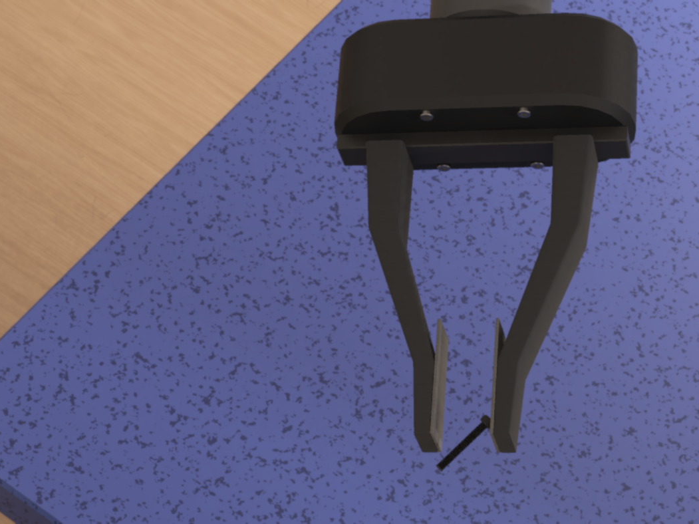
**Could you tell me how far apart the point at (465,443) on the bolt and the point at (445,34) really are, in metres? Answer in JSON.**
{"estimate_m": 0.146}

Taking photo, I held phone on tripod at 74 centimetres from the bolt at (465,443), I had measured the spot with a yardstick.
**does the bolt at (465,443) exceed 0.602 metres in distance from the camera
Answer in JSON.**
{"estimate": true}

